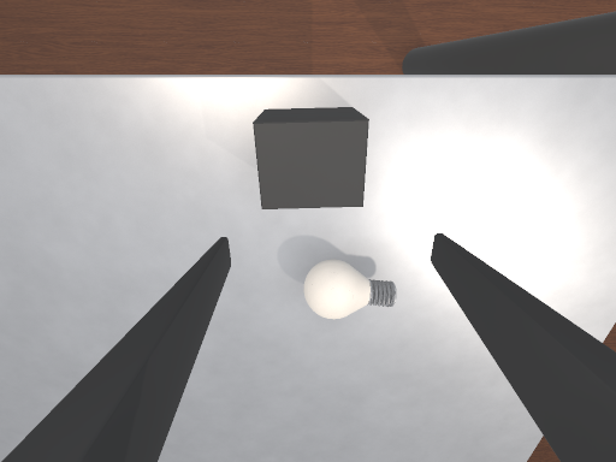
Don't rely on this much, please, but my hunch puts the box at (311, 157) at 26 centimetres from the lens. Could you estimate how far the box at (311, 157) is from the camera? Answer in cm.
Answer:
Roughly 19.5 centimetres.
